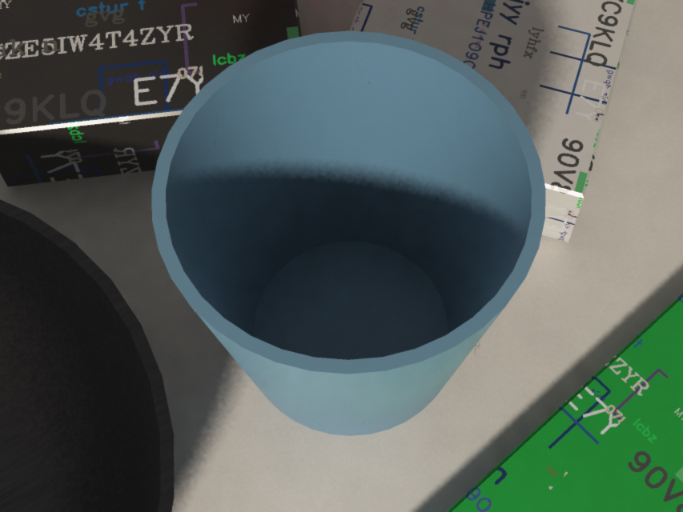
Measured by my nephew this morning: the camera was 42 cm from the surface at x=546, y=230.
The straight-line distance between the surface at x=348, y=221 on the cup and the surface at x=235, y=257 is 5 cm.
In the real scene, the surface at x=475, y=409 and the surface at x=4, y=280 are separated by 17 cm, point to point.
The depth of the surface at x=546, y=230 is 42 cm.
